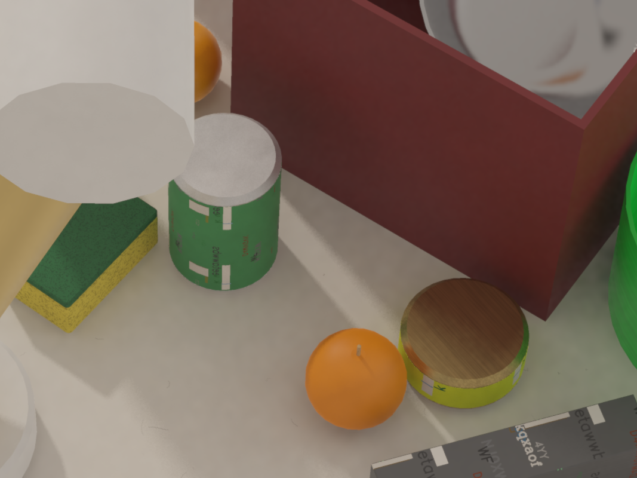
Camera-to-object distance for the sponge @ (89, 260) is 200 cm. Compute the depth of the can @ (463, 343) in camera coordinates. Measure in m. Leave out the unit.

1.98

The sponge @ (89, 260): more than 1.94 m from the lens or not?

yes

